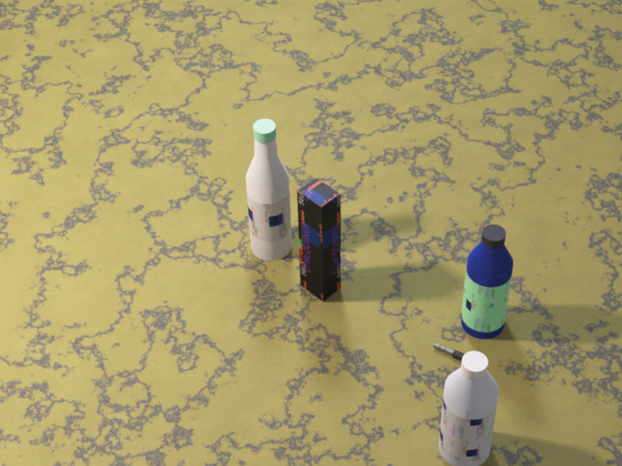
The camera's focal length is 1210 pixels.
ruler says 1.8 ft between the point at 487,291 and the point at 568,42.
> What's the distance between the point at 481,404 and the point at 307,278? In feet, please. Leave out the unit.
0.9
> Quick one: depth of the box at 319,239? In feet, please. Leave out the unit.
4.1
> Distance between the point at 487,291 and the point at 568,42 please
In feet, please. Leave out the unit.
1.8
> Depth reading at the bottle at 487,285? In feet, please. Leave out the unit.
4
